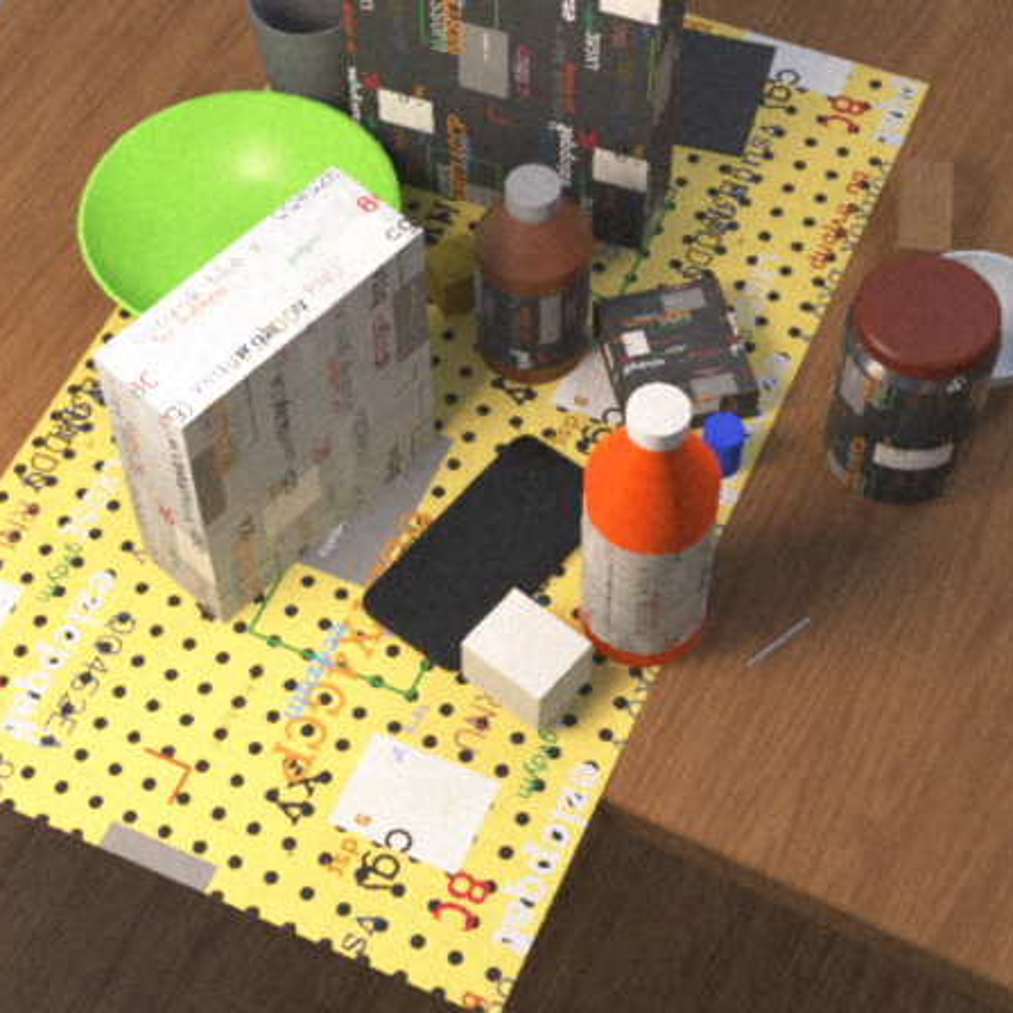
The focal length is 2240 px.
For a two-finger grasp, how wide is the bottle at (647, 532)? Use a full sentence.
The bottle at (647, 532) has a width of 64 millimetres.
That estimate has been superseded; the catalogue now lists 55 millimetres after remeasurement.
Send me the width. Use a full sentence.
The bottle at (647, 532) has a width of 55 millimetres.
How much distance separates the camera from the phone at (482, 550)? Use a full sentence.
The distance from the camera to the phone at (482, 550) is 1054 millimetres.
